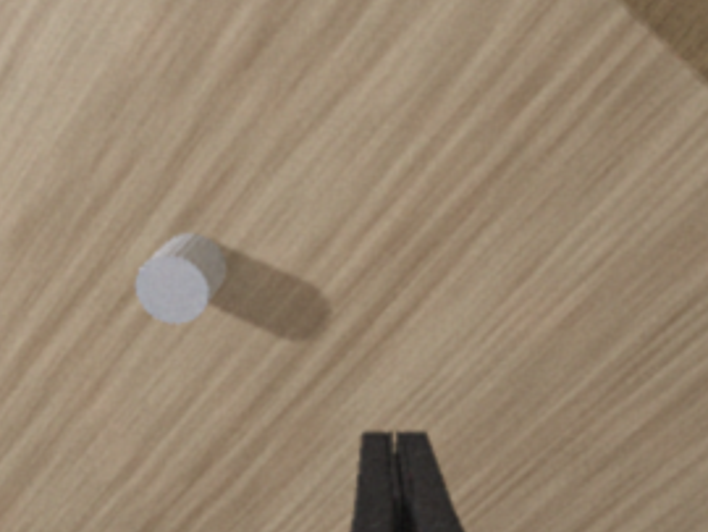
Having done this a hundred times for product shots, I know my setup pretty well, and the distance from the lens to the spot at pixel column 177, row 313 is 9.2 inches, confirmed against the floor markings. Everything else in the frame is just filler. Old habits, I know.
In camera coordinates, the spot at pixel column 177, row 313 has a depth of 9.2 inches.
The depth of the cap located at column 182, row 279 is 9 inches.
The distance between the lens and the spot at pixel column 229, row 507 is 12 inches.
